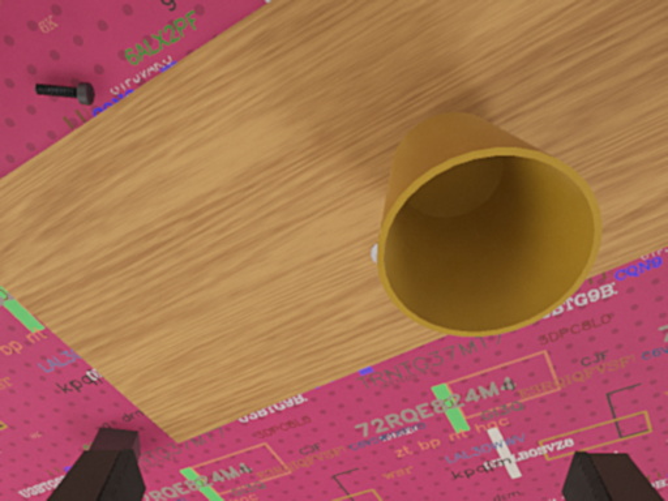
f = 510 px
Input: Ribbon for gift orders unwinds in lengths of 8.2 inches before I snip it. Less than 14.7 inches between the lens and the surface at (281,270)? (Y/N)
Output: Y
